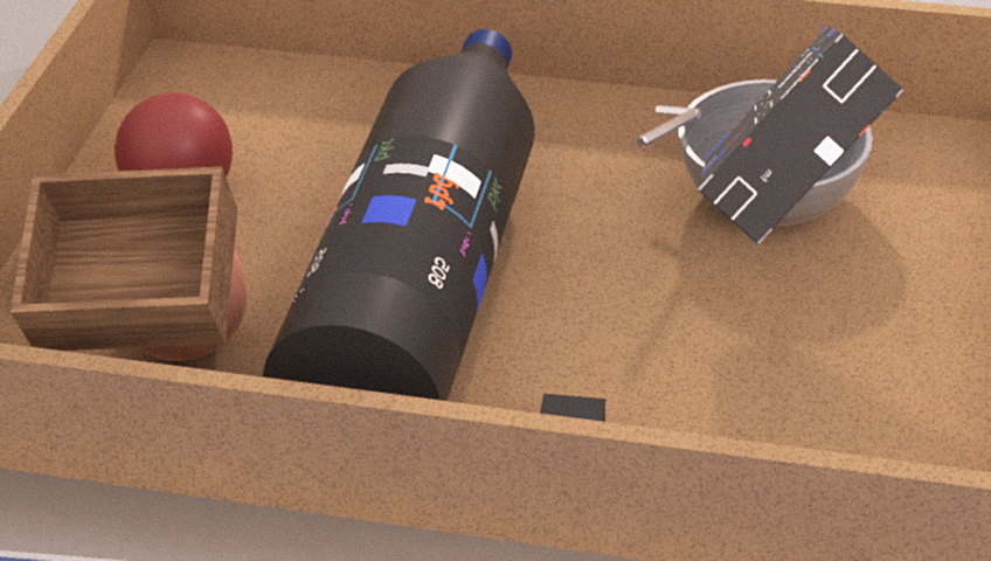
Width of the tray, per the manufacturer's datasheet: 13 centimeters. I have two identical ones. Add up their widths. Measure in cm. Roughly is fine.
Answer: 26 centimeters
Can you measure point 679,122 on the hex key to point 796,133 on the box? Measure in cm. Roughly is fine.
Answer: About 27 centimeters
